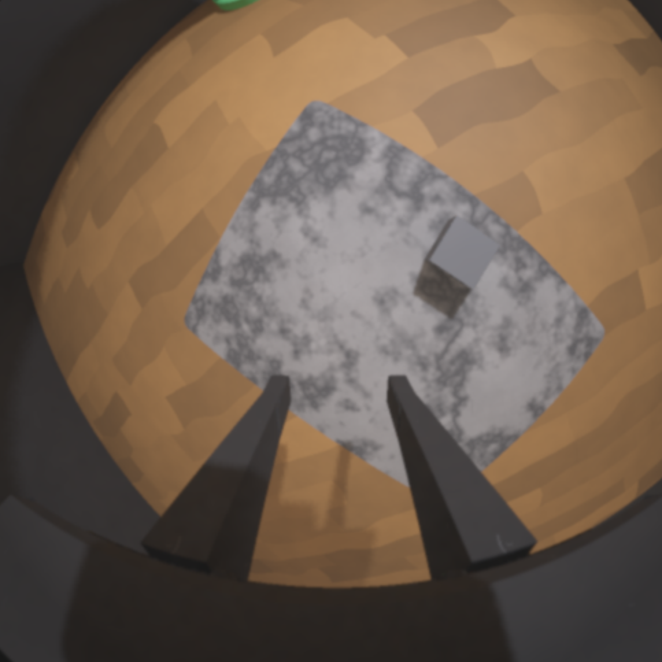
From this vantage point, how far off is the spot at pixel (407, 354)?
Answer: about 26.9 centimetres
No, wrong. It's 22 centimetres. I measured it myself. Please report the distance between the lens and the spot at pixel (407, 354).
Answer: 22 centimetres
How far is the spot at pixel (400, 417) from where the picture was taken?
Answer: about 8.7 centimetres
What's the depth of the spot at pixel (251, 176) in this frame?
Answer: about 20.9 centimetres
